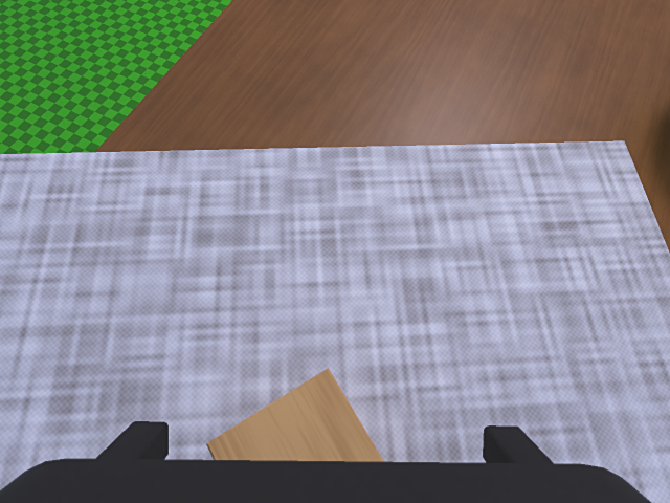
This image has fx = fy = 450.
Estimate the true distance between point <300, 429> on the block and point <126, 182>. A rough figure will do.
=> 18 centimeters
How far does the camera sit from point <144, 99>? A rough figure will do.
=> 29 centimeters
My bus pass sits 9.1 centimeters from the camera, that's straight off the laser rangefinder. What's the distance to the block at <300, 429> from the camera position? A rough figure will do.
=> 16 centimeters
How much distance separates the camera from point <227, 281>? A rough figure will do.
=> 24 centimeters
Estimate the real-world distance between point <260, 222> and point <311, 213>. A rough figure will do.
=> 3 centimeters
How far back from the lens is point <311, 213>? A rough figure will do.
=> 26 centimeters
